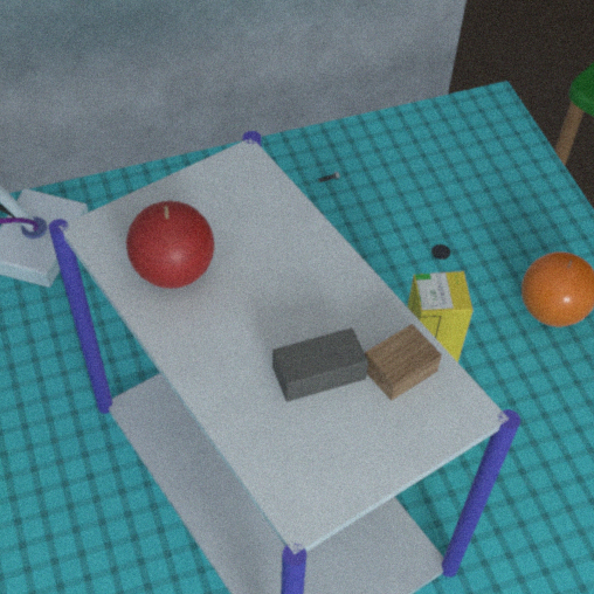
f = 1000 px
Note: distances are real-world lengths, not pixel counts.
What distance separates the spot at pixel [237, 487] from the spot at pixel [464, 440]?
32.3 cm.

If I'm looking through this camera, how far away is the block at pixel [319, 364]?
67.6 cm.

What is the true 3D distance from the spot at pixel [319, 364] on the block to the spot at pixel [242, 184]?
19.8 cm.

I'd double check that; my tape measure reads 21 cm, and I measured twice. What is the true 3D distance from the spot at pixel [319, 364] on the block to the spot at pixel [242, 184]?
21 cm.

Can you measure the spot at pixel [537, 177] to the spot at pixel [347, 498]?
71 cm.

